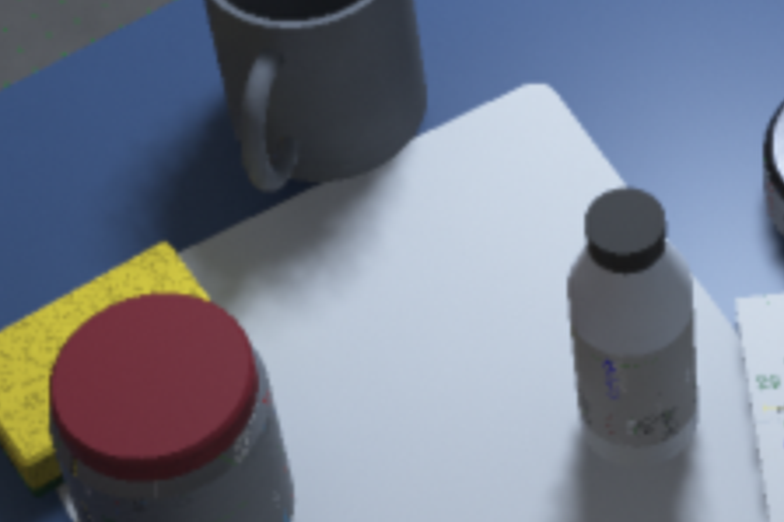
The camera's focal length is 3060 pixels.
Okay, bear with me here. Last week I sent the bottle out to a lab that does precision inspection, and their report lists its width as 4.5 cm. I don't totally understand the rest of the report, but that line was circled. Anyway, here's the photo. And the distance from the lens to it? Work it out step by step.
Real size ≈ 4.5 cm, as given
Opposite edges: (573, 331), (692, 323)
Size in pixels = sqrt((692 - 573)^2 + (331 - 323)^2) = 119 px
Depth = focal length * real size / size in pixels = 3060 * 4.5 / 119 = 115.7 cm
